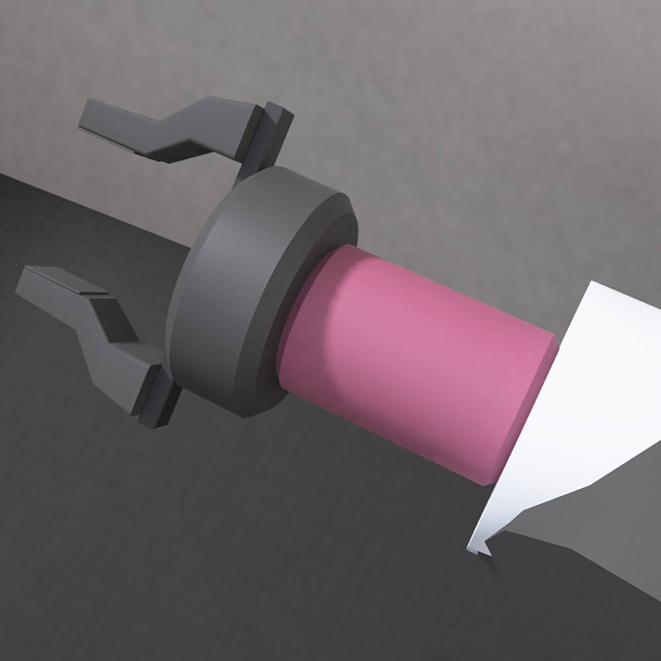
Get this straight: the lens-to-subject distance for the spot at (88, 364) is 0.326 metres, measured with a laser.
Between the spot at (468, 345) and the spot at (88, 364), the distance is 0.134 metres.
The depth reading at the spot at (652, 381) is 0.255 metres.
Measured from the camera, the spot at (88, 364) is 0.326 metres away.
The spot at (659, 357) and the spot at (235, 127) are 0.151 metres apart.
